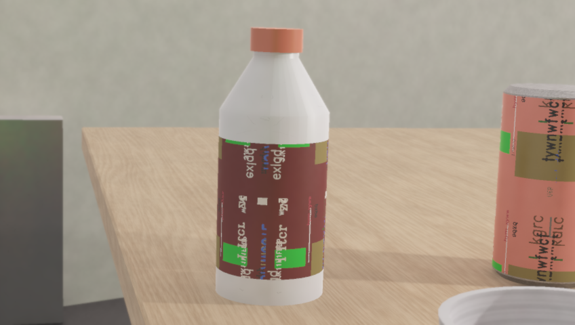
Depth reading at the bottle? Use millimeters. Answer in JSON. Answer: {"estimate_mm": 551}
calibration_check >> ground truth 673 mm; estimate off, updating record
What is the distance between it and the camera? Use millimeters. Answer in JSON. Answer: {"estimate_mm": 673}
